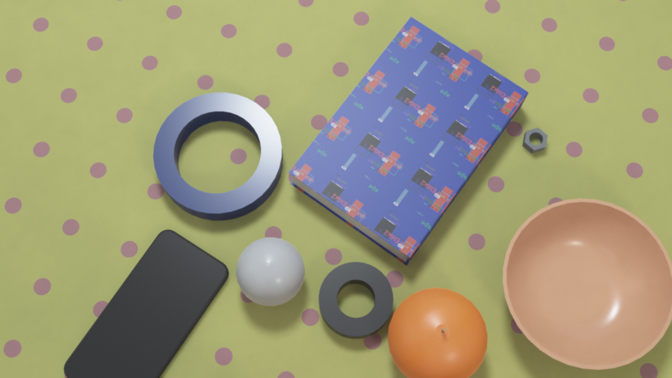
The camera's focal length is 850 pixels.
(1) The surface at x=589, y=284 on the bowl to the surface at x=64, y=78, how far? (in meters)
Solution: Just about 0.5 meters.
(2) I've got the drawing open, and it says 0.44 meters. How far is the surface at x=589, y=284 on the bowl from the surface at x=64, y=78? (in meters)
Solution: 0.44 meters, going by the figure you gave.
